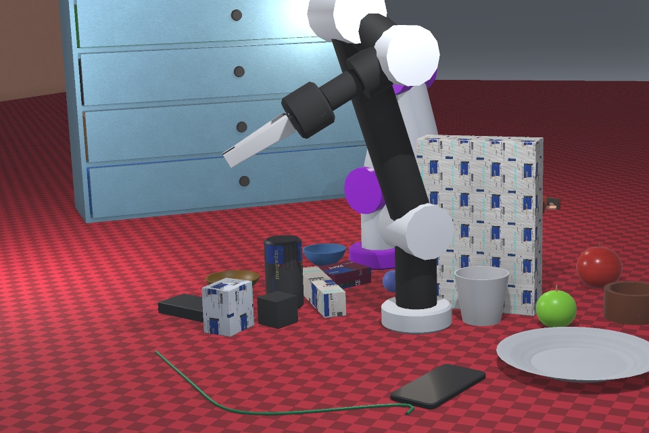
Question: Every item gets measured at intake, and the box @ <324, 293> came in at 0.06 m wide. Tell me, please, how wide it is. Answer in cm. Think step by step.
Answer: Real size = 6.0 cm (from the question)
Answer: 6.0 cm
